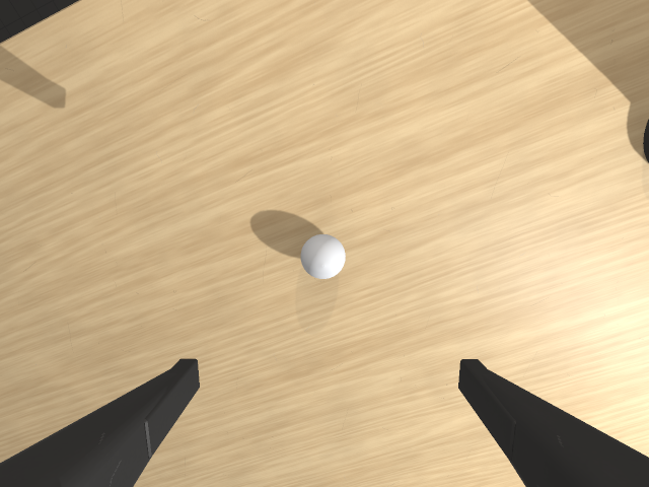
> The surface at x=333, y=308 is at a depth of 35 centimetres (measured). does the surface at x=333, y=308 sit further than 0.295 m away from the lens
Yes
